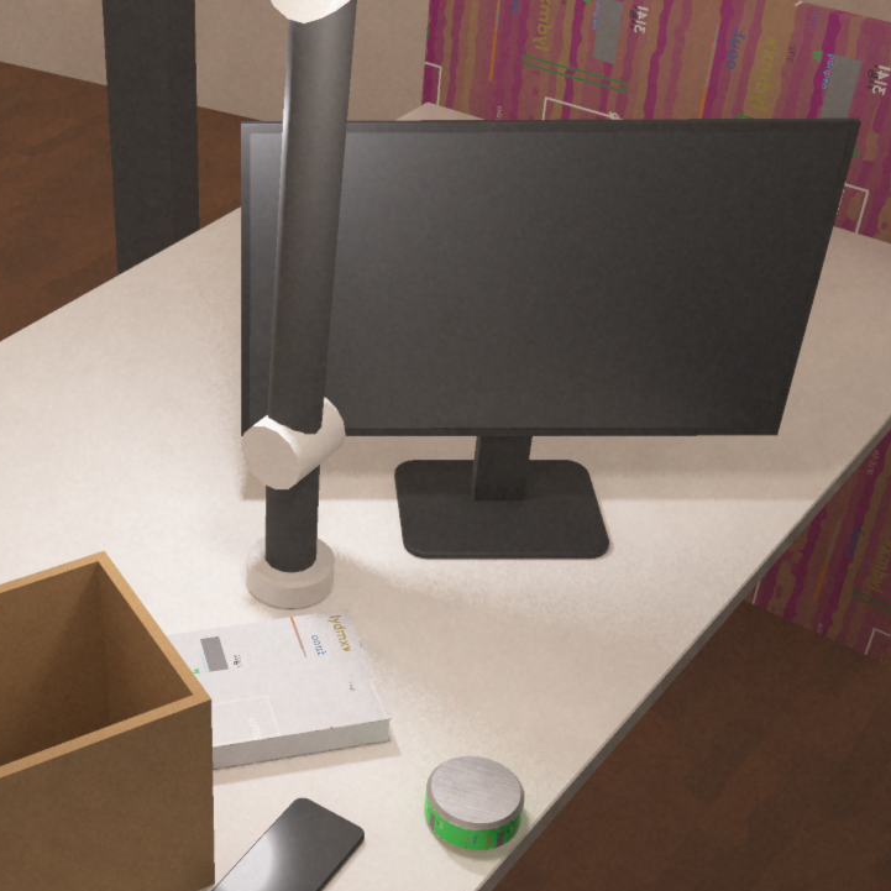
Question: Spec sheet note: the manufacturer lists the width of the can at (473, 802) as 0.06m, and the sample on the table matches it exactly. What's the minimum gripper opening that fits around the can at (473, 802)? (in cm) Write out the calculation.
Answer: True size = 6.0 cm (as stated)
There's nothing to calculate: the width is 6.0 cm.
